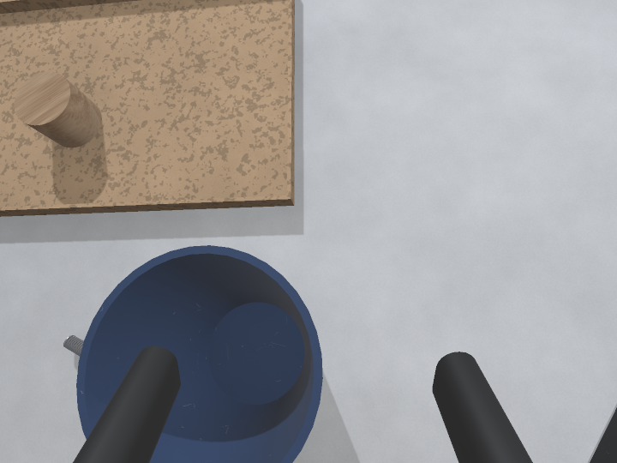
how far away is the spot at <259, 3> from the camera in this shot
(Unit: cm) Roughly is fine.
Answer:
27 cm
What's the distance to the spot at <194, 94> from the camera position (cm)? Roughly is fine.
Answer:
26 cm
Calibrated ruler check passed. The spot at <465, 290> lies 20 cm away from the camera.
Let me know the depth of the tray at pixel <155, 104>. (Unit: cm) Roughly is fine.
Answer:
24 cm
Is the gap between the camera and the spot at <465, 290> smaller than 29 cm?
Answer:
Yes
